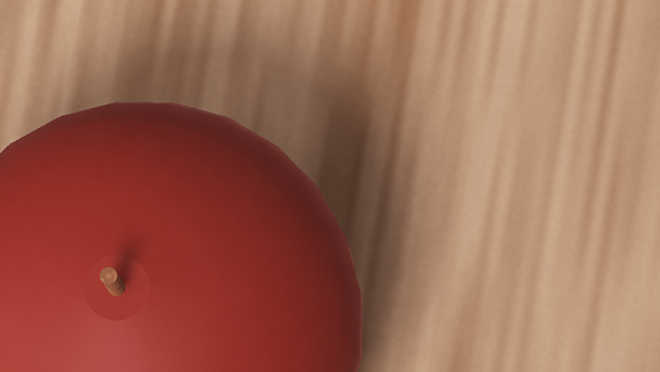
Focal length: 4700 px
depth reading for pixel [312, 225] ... 27.6 inches
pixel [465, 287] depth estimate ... 29.3 inches
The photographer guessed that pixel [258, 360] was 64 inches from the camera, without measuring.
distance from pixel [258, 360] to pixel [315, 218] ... 1 inch
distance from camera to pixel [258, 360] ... 27.1 inches
